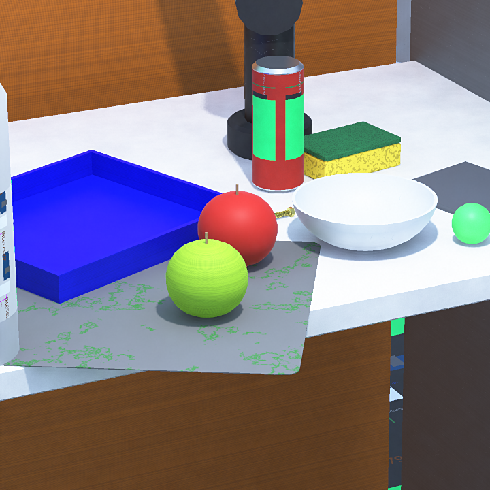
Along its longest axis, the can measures 0.14 meters.
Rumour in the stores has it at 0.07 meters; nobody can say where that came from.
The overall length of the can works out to 0.14 meters.
